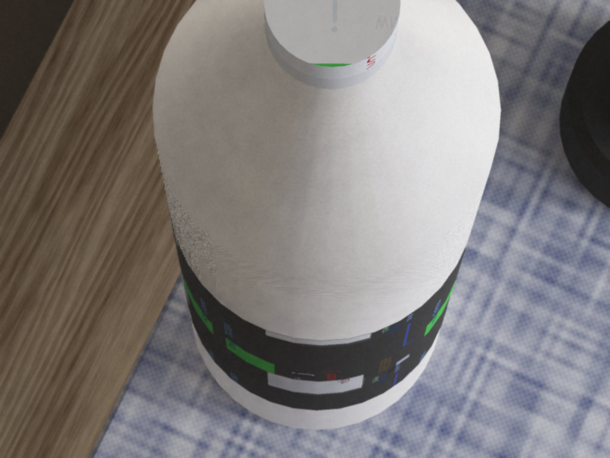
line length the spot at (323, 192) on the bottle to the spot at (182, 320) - 26.5 centimetres
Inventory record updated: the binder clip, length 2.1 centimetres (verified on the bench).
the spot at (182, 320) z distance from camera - 80.3 centimetres
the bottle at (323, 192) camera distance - 54.5 centimetres
